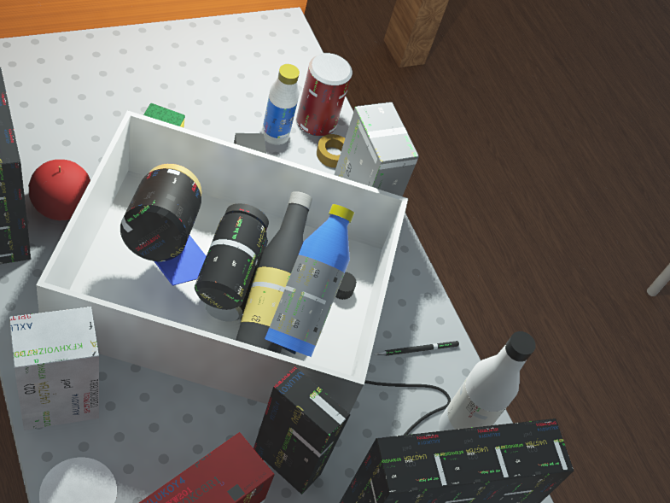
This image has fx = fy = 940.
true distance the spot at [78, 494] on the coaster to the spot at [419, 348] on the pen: 48.2 centimeters
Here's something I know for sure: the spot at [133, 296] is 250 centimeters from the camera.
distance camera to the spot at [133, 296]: 250 centimeters
